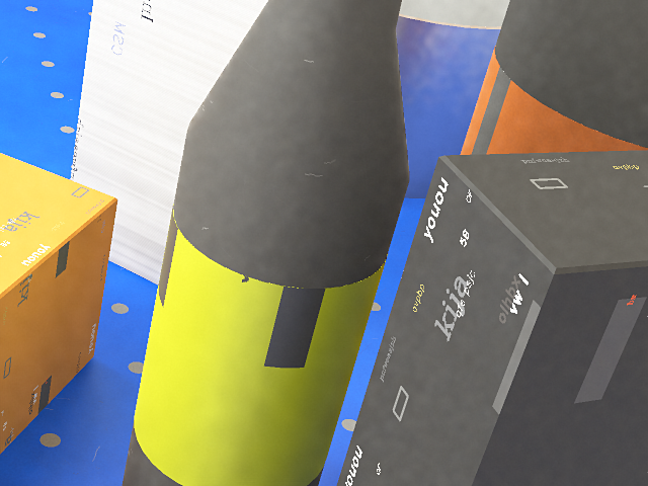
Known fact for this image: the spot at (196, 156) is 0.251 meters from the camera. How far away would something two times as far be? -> 0.502 meters
